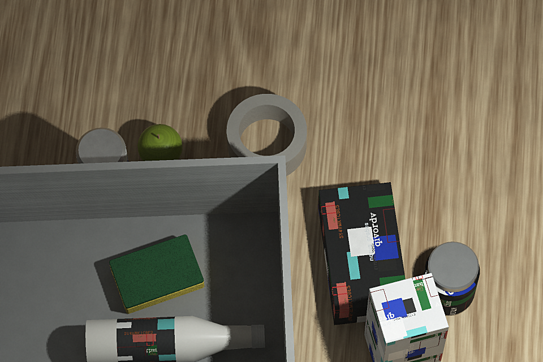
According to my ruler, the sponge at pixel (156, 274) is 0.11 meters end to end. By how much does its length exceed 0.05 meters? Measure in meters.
0.06 meters
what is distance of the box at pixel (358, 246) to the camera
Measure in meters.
2.65 meters
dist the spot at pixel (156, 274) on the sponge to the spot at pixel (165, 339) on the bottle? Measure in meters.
0.11 meters
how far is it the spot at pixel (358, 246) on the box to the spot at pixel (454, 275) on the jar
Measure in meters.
0.14 meters
